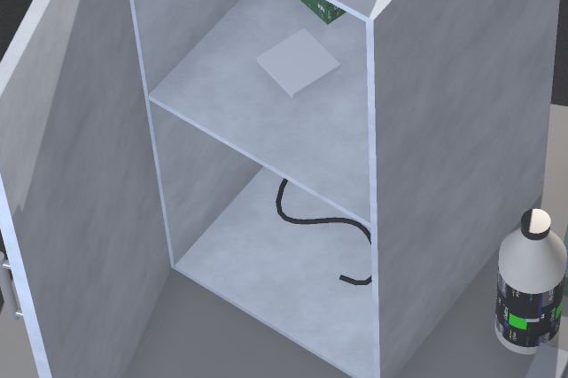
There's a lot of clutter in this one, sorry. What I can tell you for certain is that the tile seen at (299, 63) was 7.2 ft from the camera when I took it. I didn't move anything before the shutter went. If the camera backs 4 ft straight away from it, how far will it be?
11.2 ft
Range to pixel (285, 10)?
7.4 ft
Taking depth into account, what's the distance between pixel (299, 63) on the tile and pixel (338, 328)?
1.1 ft
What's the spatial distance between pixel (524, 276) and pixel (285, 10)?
1.2 ft
